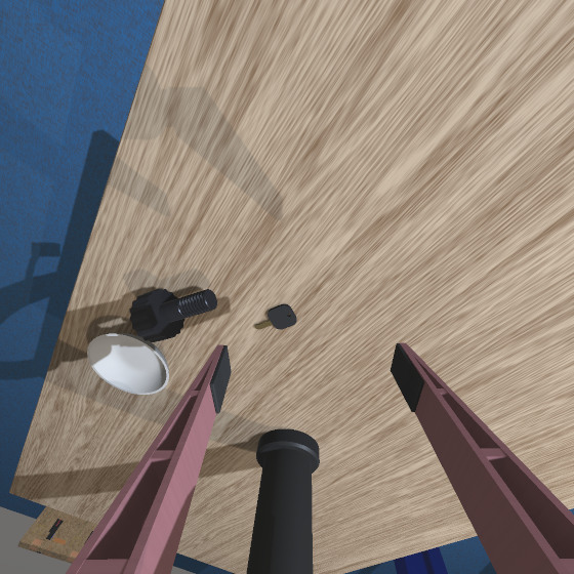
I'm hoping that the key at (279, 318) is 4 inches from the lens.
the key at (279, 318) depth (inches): 10
